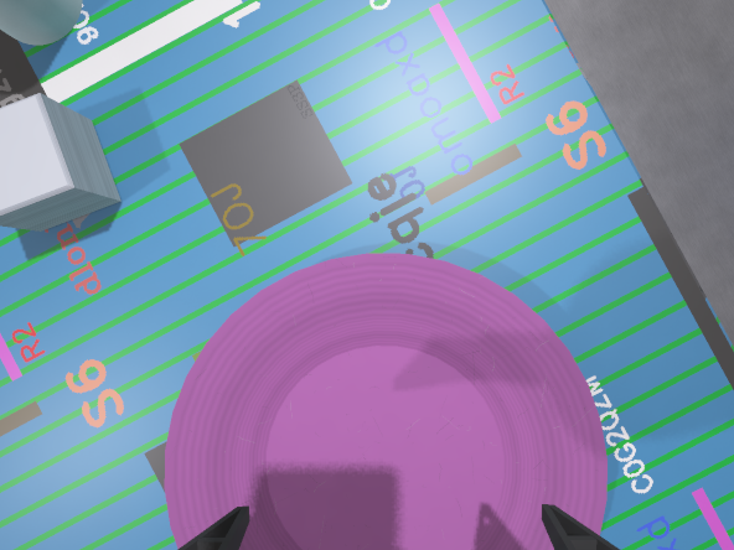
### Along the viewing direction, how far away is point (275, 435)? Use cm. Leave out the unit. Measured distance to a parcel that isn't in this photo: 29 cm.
21.1

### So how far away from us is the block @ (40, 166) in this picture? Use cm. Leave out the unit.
18.3

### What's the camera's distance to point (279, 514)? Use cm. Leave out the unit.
21.1

